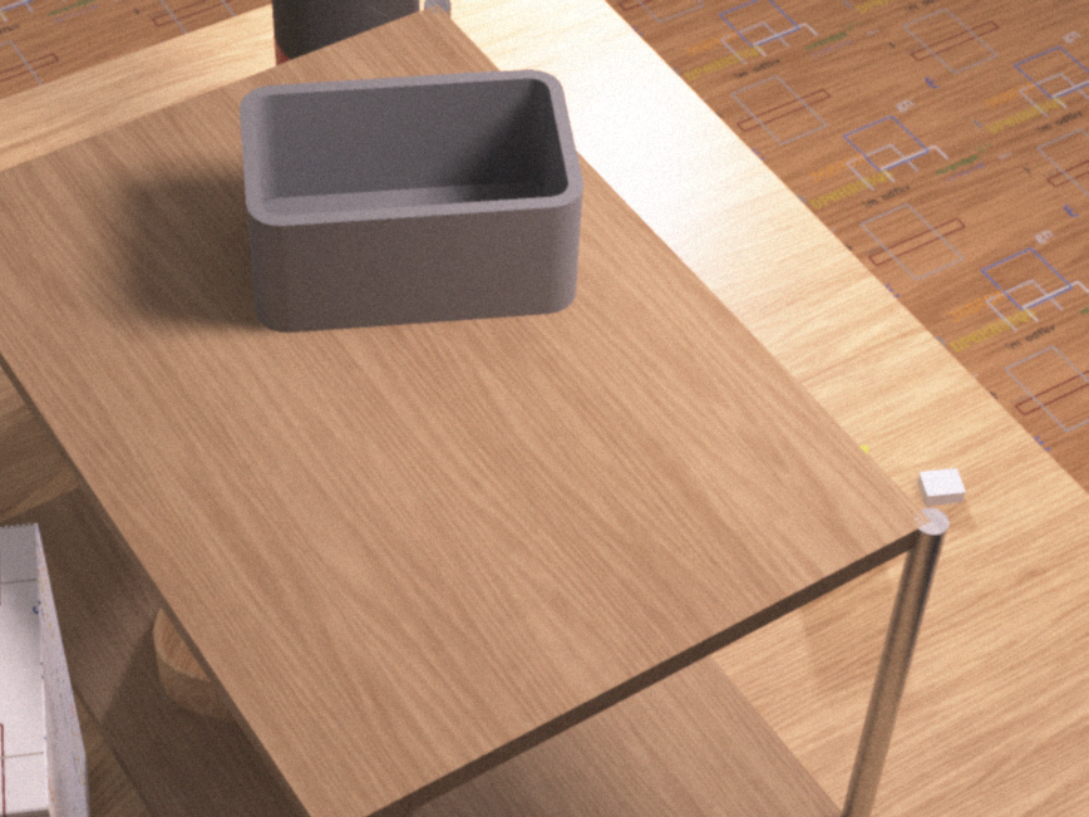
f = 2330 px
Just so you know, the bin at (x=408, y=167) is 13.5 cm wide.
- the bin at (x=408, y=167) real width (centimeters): 13.5
